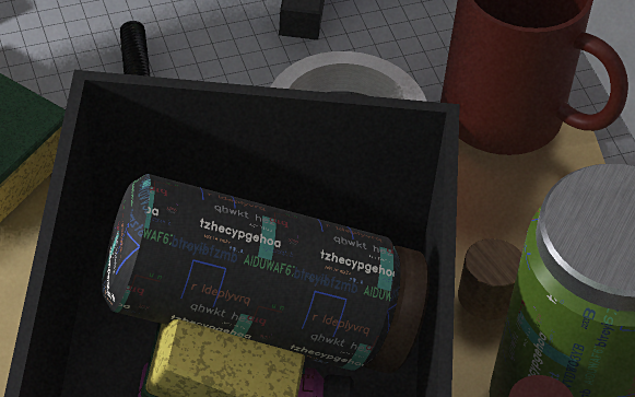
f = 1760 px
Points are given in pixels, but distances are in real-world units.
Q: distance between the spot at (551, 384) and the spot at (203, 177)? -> Around 25.3 cm.
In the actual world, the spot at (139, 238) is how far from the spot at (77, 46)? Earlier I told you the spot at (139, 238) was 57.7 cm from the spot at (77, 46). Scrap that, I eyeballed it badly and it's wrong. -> Around 31.3 cm.
